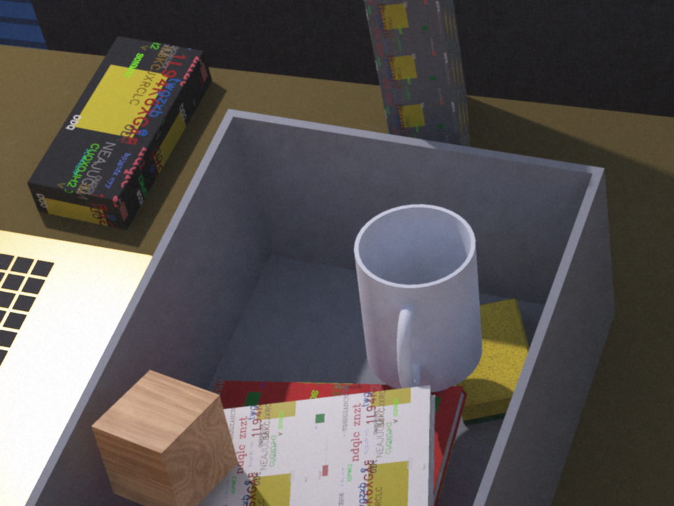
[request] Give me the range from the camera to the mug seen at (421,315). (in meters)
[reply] 1.43
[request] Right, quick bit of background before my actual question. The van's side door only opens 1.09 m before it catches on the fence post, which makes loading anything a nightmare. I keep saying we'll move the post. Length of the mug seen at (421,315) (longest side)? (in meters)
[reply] 0.14
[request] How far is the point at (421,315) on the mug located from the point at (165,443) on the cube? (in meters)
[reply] 0.21
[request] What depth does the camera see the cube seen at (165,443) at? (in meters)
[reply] 1.35
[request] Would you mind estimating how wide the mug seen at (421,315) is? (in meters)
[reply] 0.08
